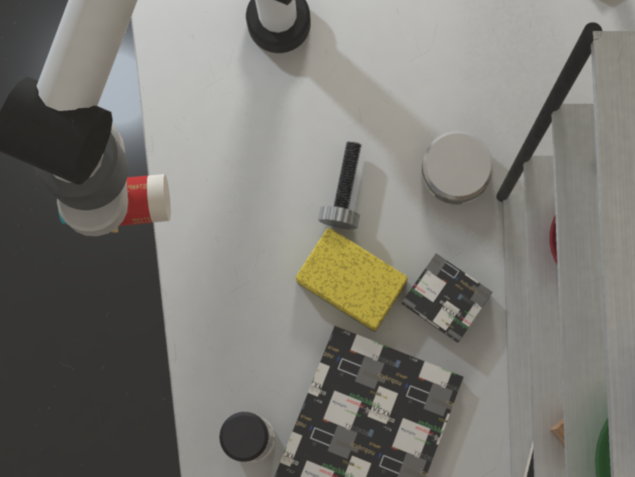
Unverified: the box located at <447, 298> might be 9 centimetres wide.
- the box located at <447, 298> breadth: 8 centimetres
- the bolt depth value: 152 centimetres
